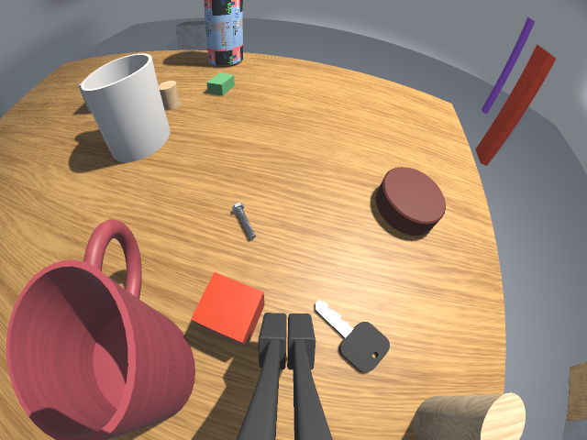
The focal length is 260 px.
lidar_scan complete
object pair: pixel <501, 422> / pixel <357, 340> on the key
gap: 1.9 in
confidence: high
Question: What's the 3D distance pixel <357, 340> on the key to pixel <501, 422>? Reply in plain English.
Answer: The vector from pixel <357, 340> on the key to pixel <501, 422> has a length of 1.9 in.

